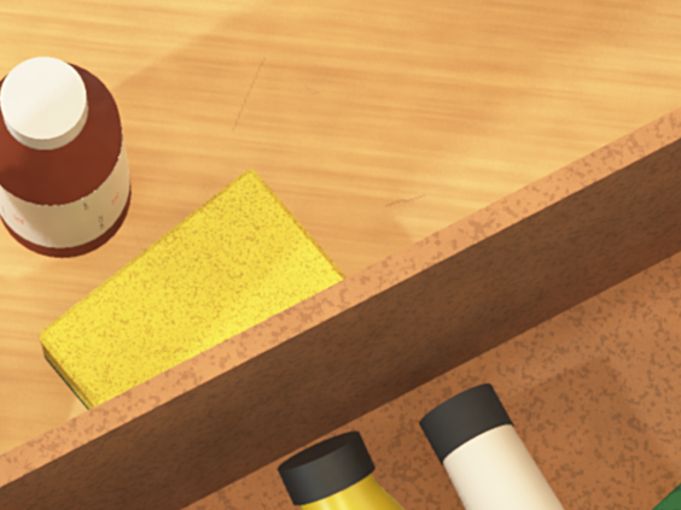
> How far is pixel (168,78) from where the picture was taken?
Depth: 1.68 metres.
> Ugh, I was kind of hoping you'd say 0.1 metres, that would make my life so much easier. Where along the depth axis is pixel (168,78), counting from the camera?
Maybe 1.68 metres.
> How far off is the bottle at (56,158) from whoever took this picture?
It's about 1.57 metres away.
